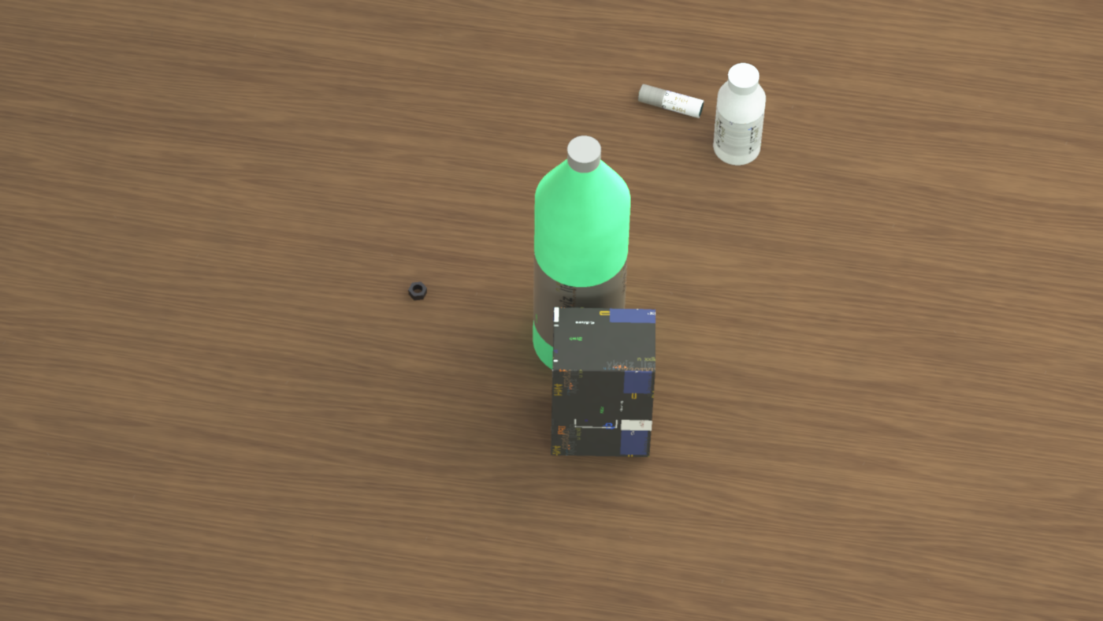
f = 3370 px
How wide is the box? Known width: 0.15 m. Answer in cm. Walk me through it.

Physical size ≈ 15.0 cm (your figure)
Answer: 15.0 cm
